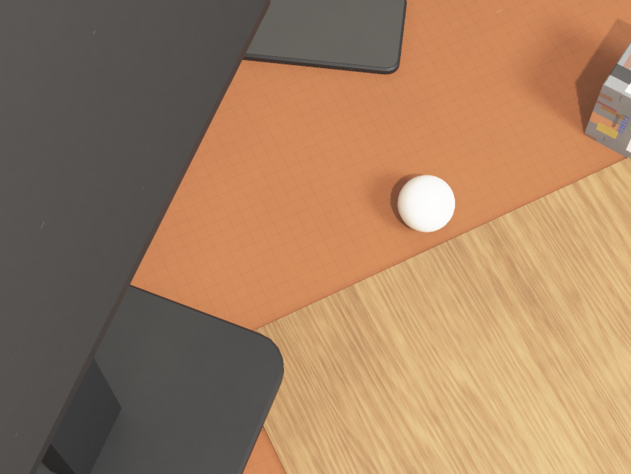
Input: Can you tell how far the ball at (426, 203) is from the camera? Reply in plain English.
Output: The ball at (426, 203) has a depth from the camera of 825 mm.
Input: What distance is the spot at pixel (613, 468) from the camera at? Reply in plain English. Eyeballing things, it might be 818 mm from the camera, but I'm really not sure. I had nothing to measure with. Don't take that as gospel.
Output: Seen from the camera, the spot at pixel (613, 468) lies at a depth of 782 mm.
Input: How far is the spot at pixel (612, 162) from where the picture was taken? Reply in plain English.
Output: Seen from the camera, the spot at pixel (612, 162) lies at a depth of 879 mm.
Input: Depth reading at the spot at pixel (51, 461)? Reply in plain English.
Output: The range from the camera to the spot at pixel (51, 461) is 737 mm.
